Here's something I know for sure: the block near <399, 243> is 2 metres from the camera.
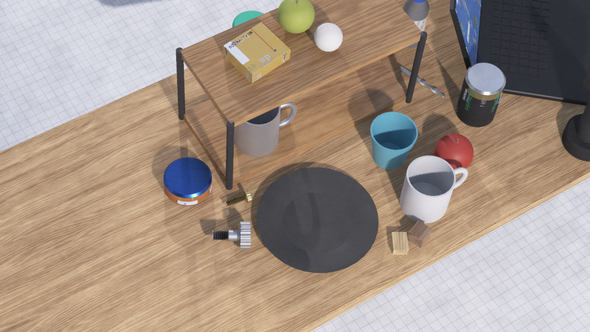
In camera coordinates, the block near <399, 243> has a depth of 2 metres.
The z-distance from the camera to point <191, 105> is 2.1 metres.
